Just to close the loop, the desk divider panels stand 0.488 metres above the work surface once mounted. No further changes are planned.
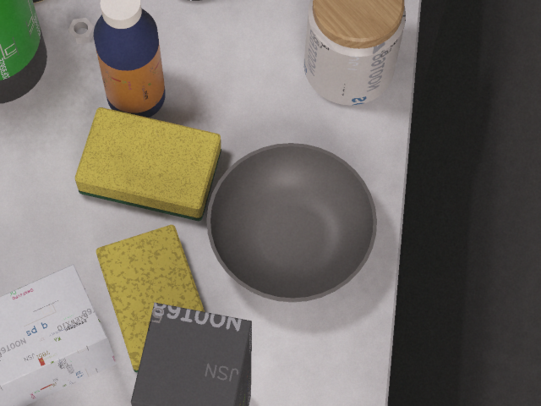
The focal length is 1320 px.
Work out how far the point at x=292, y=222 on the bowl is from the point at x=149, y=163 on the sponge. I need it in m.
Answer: 0.126 metres.
